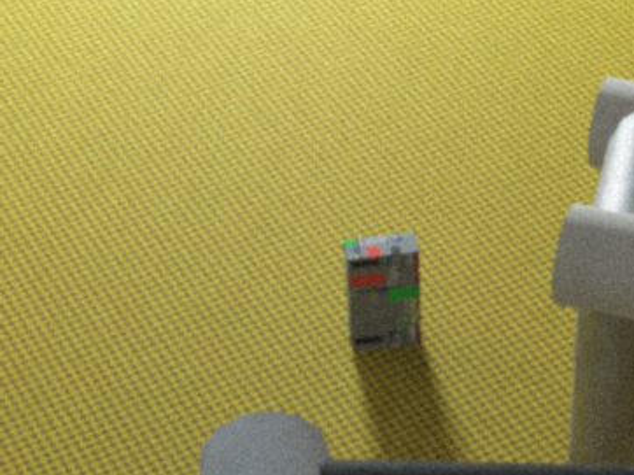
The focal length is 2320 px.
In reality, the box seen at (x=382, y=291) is 0.09 metres wide.
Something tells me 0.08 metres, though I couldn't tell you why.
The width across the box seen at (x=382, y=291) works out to 0.09 metres.
